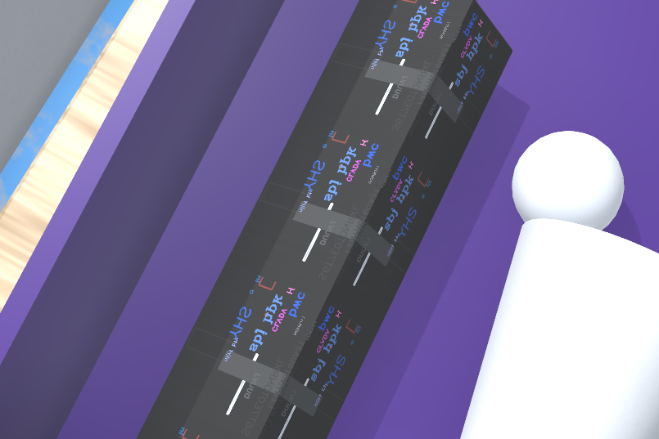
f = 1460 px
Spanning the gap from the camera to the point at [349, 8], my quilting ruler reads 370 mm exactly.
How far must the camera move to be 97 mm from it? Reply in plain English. That comes to 273 mm.
